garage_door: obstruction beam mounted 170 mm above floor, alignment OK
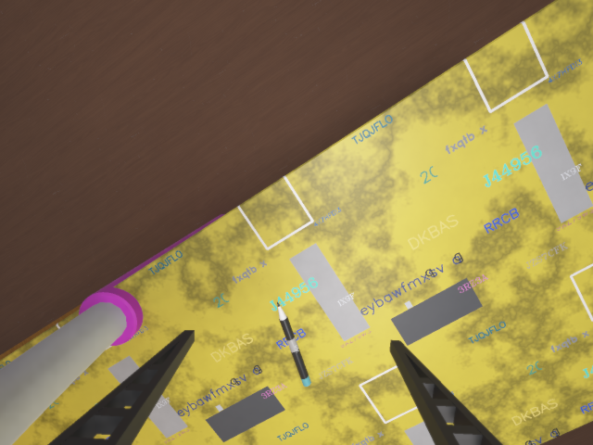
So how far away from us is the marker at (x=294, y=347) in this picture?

453 mm

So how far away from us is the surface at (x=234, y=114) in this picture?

1034 mm

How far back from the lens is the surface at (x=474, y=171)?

406 mm

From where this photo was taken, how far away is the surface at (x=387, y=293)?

445 mm

